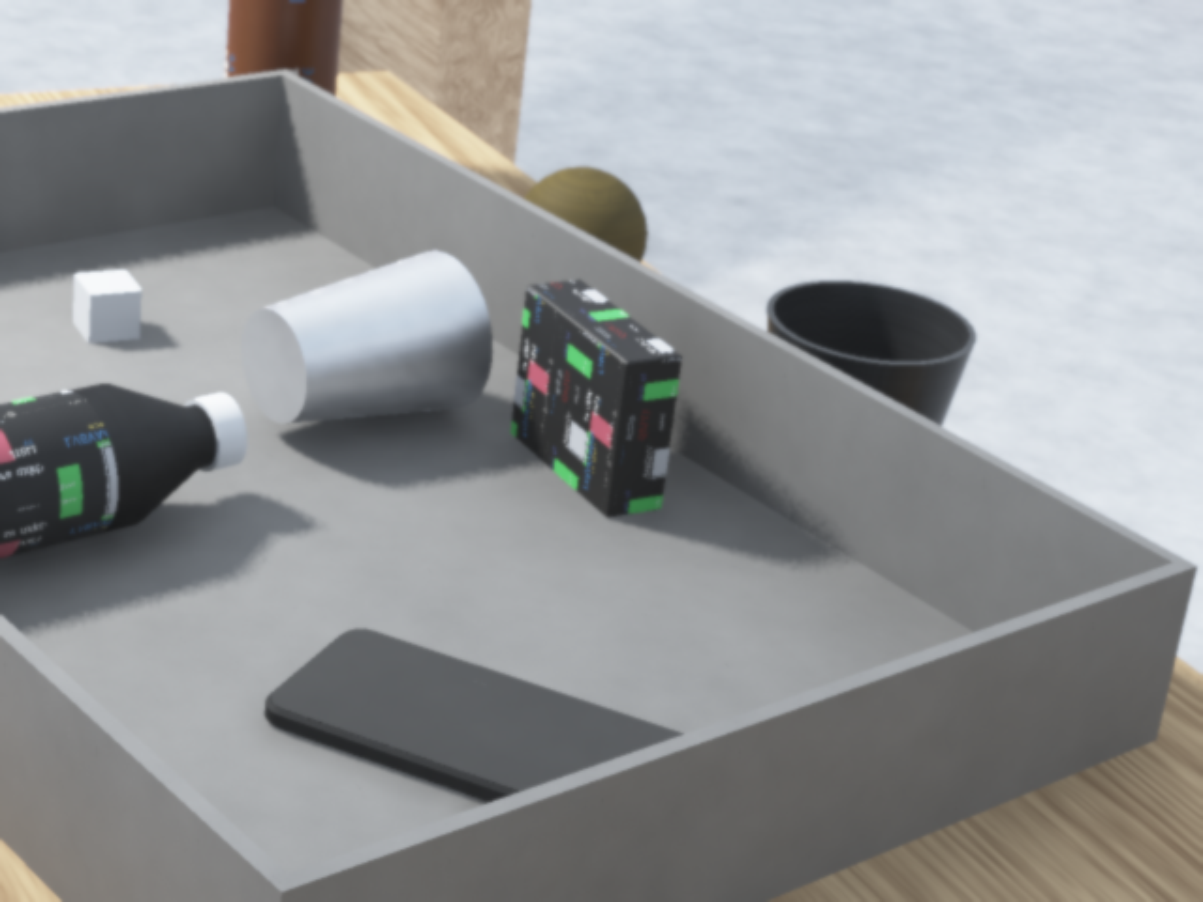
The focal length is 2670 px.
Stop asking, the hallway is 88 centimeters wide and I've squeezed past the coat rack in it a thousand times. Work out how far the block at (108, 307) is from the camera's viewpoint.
121.4 centimeters.
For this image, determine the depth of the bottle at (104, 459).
102 centimeters.
